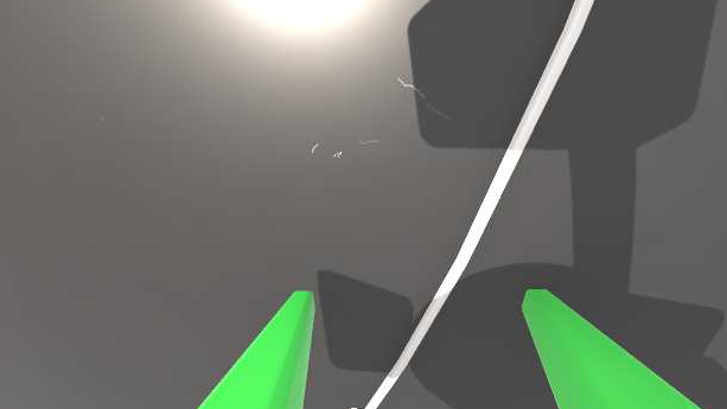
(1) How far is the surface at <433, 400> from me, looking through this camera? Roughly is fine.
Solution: 6 inches
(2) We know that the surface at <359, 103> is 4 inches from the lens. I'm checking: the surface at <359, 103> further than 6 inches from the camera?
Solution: Nope
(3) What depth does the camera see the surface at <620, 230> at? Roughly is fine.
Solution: 4 inches
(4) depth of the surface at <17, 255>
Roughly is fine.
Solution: 6 inches
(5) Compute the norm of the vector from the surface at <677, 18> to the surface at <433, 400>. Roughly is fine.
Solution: 6 inches
